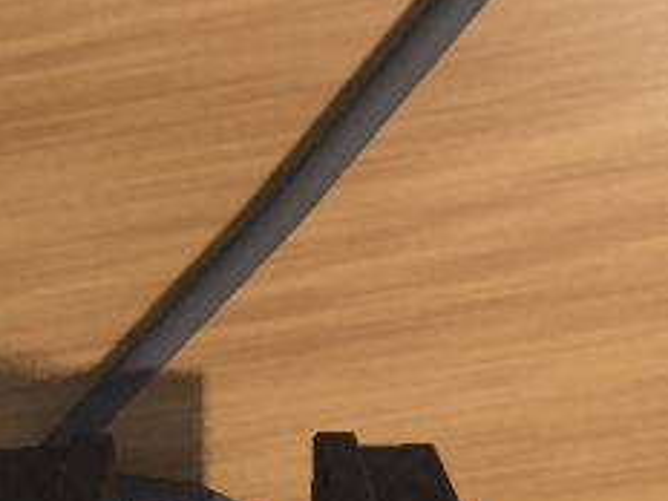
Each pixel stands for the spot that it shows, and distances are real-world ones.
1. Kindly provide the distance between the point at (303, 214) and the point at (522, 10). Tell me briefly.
That's roughly 4.2 centimeters.
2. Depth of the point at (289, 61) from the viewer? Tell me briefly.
The camera is 14.5 centimeters from the point at (289, 61).
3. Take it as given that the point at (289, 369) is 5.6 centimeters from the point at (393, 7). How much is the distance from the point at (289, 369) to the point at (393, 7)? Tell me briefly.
That's given as 5.6 centimeters.
